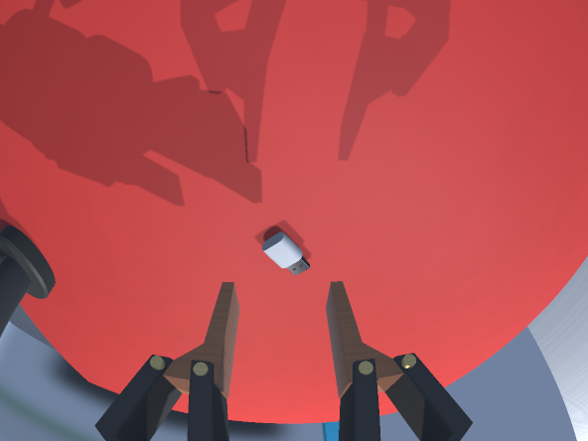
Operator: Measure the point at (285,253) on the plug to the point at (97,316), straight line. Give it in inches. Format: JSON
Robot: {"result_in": 9.4}
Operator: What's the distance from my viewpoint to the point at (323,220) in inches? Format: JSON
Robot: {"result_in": 5.6}
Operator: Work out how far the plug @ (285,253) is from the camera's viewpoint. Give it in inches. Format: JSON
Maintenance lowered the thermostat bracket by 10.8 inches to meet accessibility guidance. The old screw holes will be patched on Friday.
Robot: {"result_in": 5.6}
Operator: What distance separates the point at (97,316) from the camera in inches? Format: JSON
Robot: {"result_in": 7.8}
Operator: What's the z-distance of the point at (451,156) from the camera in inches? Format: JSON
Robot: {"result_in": 4.8}
